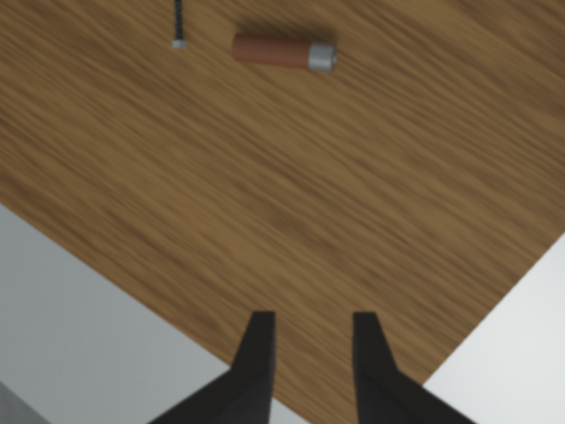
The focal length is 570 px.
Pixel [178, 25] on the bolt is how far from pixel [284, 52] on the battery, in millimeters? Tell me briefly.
roughly 80 mm
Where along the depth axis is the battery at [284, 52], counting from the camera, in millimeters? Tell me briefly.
It's roughly 348 mm from the lens.
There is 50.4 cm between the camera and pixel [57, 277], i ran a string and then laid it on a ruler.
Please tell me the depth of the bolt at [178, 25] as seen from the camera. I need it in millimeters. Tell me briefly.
376 mm.
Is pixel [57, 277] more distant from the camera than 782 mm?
nope
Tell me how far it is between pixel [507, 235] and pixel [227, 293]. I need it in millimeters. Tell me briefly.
212 mm
